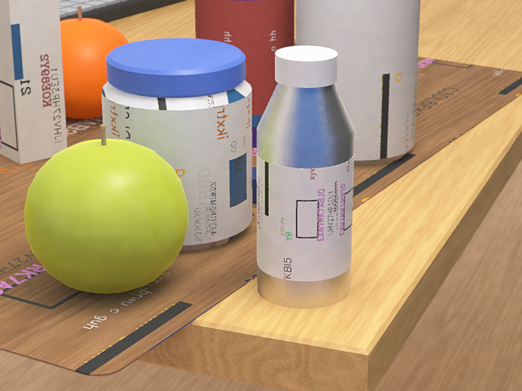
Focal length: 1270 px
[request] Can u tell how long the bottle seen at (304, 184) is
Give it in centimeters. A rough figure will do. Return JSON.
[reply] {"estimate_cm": 13}
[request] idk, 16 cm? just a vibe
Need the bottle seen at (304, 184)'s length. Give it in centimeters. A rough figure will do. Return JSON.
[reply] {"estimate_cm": 13}
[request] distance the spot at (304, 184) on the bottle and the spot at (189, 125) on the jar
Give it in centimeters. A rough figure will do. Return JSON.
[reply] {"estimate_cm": 9}
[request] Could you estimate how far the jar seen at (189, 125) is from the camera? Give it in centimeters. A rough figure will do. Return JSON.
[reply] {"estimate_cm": 66}
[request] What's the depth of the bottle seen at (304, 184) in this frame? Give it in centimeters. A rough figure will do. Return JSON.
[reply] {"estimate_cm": 61}
